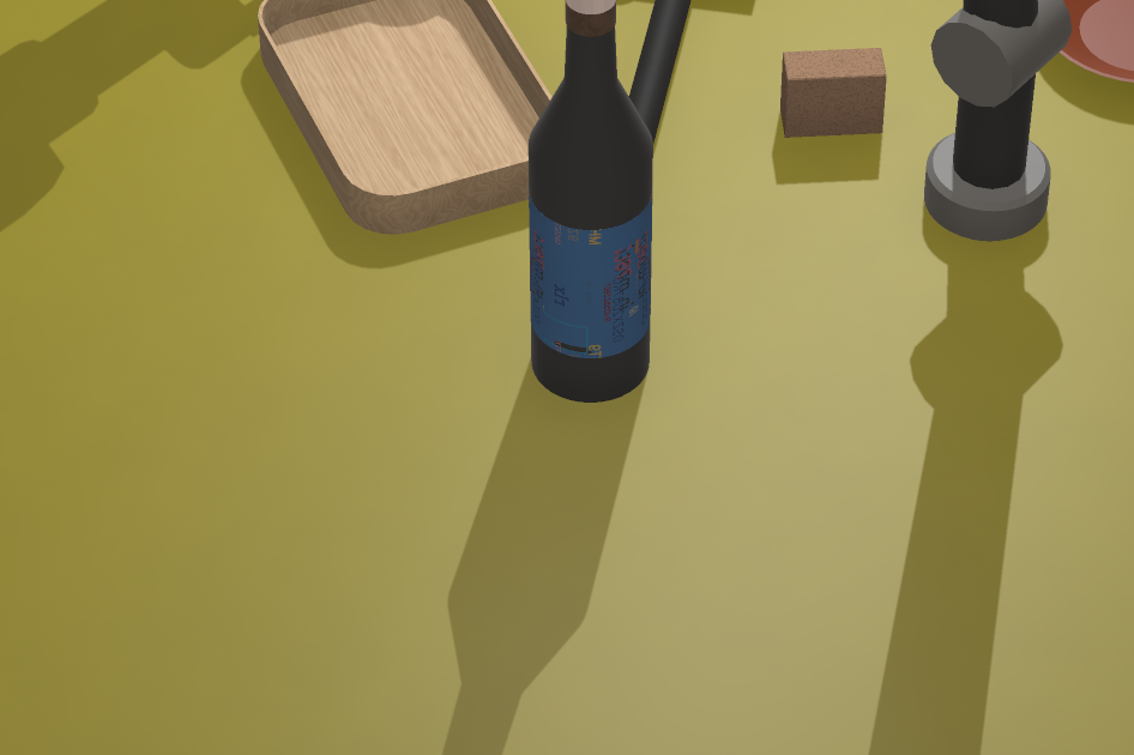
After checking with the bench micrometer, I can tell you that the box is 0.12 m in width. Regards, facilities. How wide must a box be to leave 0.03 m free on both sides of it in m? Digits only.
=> 0.18
